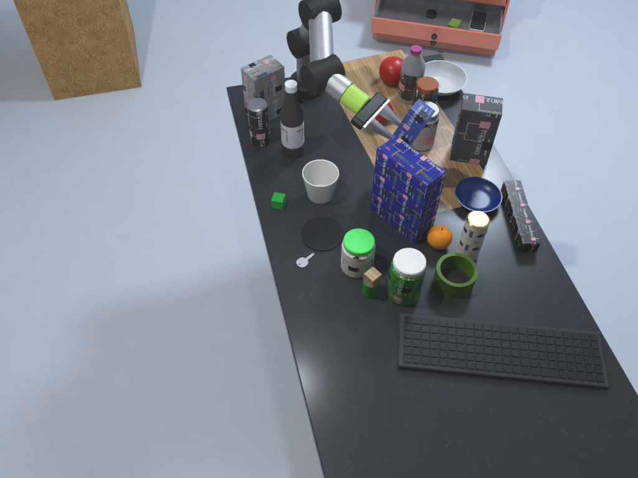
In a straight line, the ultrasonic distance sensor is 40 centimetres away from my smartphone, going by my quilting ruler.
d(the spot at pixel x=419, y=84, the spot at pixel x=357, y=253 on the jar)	54 centimetres
